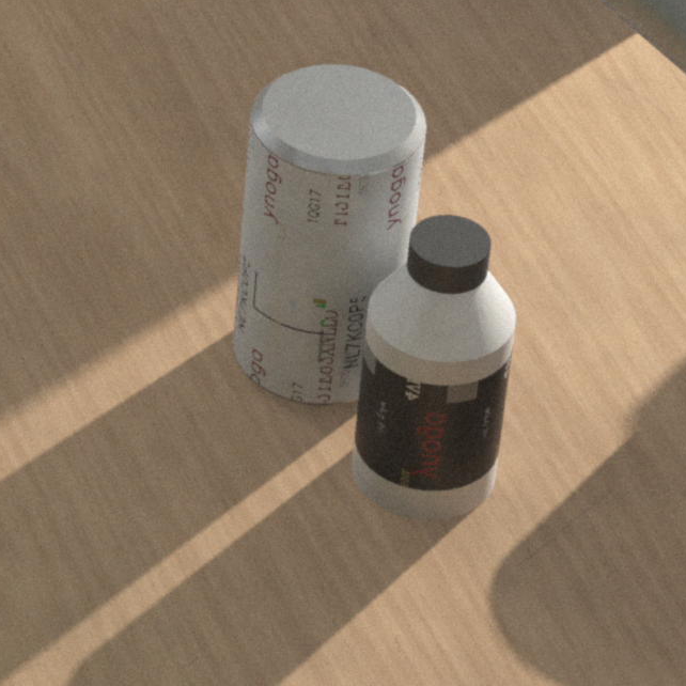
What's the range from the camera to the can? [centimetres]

approximately 165 cm

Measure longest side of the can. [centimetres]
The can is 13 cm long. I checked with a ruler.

13 cm

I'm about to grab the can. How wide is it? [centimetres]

approximately 6 cm

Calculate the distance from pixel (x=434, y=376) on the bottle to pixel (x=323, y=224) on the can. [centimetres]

approximately 7 cm

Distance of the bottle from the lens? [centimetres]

approximately 158 cm

